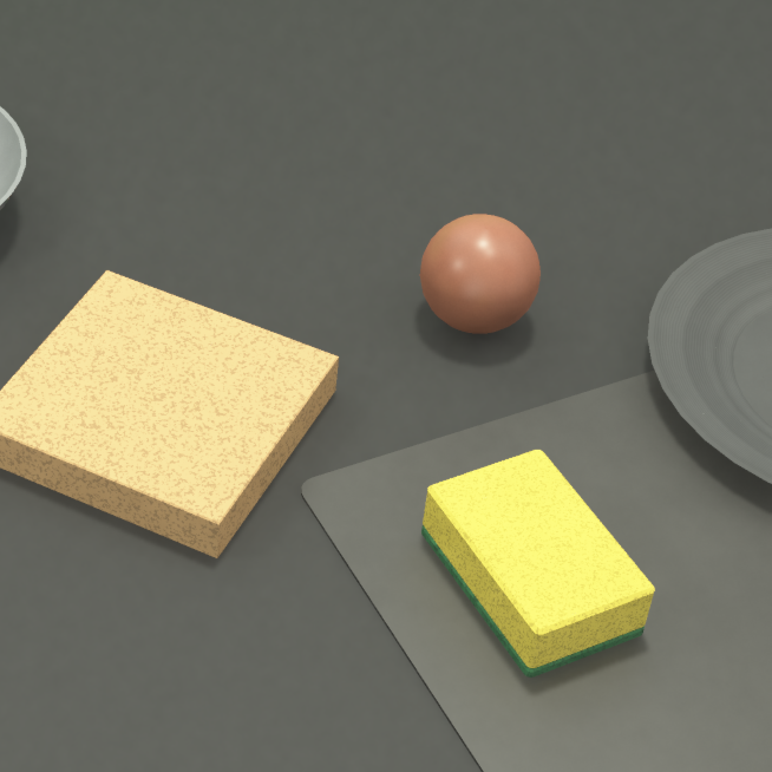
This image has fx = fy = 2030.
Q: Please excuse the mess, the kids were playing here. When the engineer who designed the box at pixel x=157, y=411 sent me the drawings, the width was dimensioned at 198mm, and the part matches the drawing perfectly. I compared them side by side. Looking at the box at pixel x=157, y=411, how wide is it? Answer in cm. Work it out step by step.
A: Physical span = 19.8 cm, as given
So the width is 19.8 cm.
